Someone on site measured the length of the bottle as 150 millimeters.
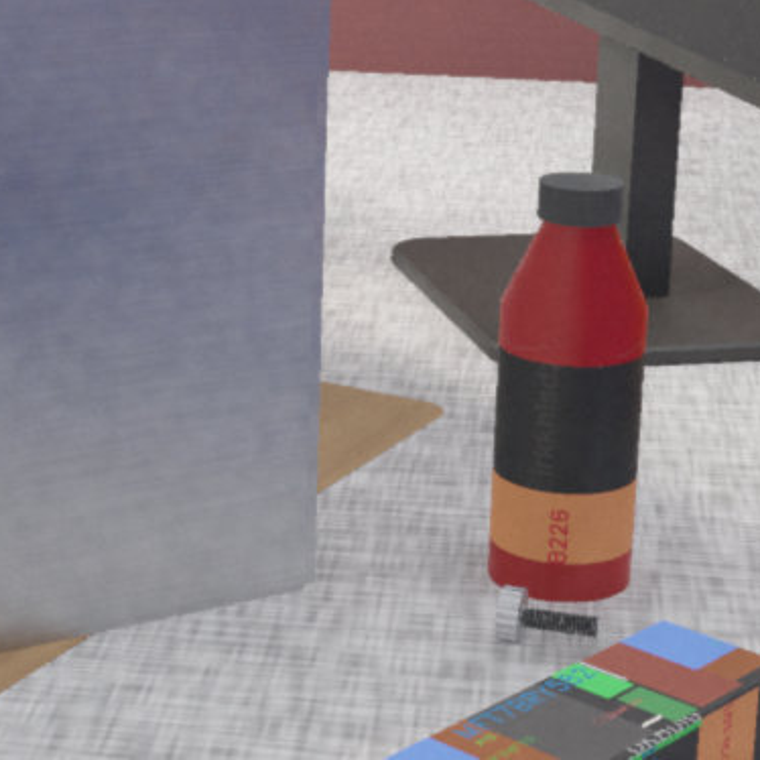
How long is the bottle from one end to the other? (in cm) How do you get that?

Real span ≈ 15.0 cm (as stated)
There's nothing to calculate: the length is 15.0 cm.
